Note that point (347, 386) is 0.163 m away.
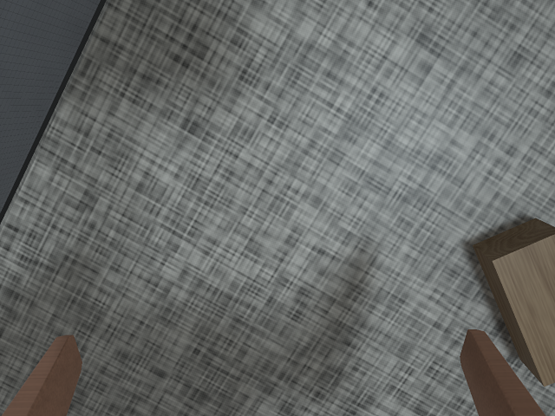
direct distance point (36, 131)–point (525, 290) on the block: 0.842 m
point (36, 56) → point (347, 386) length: 0.699 m
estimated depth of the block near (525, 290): 0.139 m
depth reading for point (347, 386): 0.163 m
